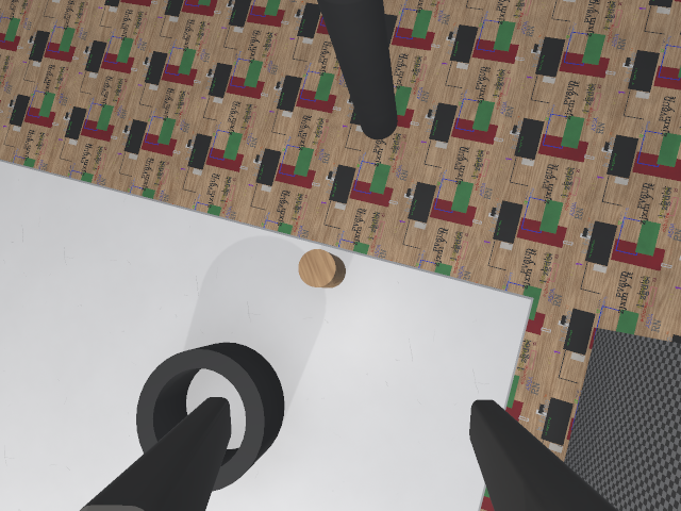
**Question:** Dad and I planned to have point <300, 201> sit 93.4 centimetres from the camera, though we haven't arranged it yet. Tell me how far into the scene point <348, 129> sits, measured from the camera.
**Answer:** About 104.6 centimetres.

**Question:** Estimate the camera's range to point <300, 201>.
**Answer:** It's roughly 105.2 centimetres from the lens.

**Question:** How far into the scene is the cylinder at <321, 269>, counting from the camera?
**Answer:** It's roughly 32 centimetres from the lens.

